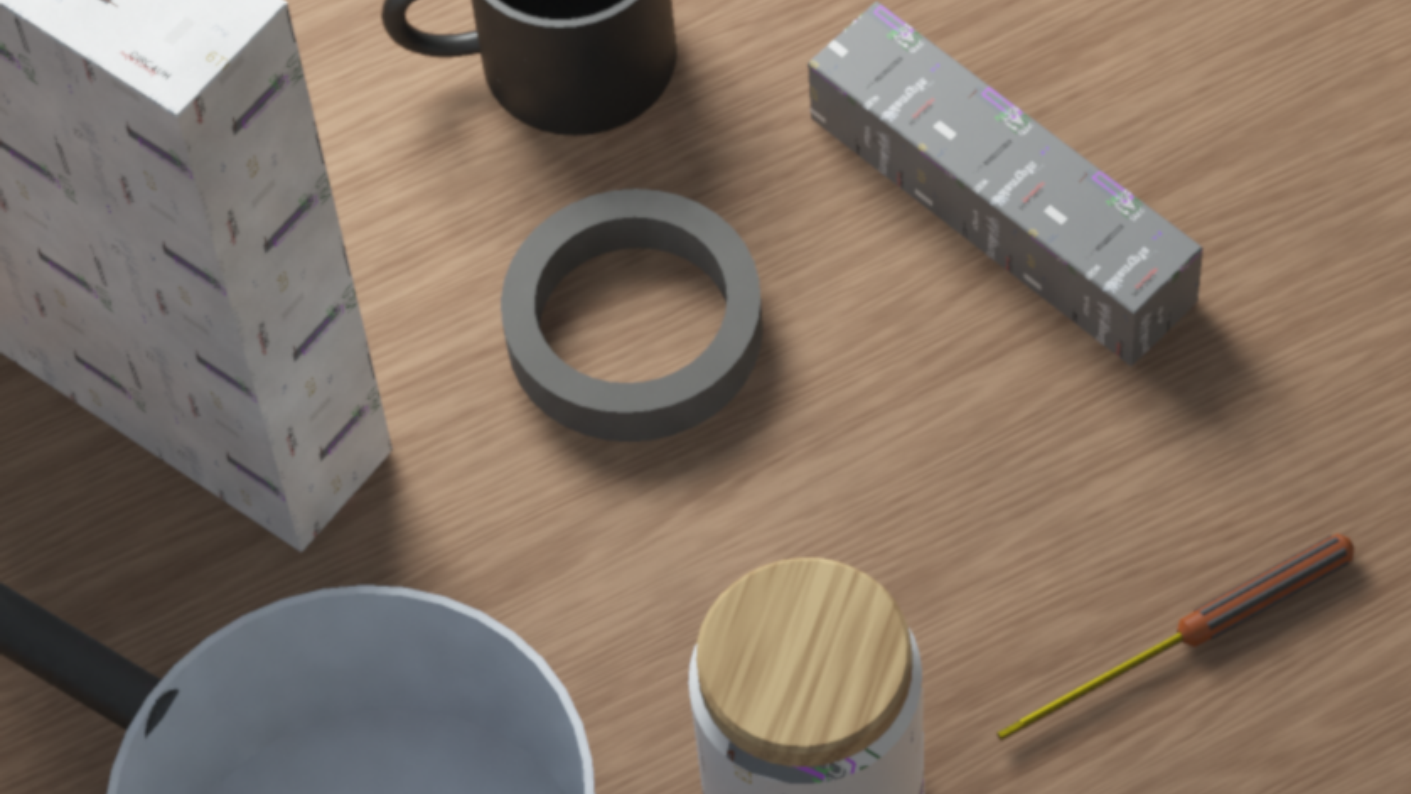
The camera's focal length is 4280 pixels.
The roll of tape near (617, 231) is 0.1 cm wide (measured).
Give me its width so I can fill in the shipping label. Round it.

0.1 cm can't be right. It looks like about 0.1 meters.

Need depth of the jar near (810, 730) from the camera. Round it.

1.5 meters

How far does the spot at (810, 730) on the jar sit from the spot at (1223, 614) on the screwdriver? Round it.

0.2 meters

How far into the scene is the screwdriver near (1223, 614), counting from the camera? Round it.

1.6 meters

